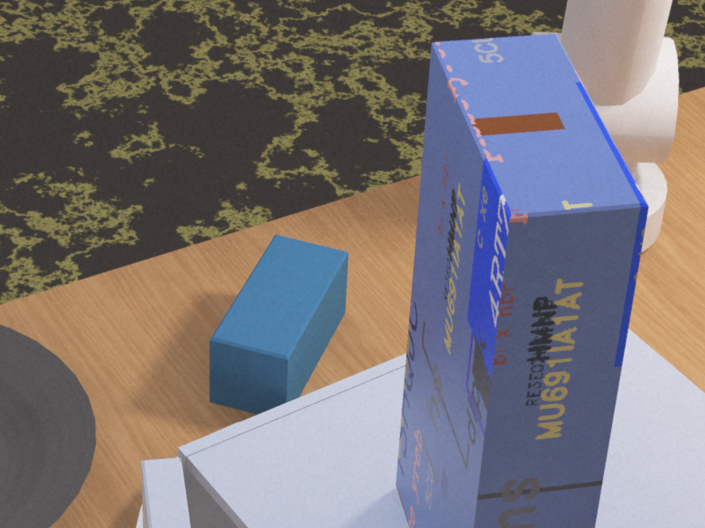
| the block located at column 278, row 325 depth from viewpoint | 43 inches |
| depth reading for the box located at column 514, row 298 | 21 inches |
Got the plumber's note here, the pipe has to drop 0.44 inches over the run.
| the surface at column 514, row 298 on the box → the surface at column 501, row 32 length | 93 inches |
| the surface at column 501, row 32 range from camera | 113 inches |
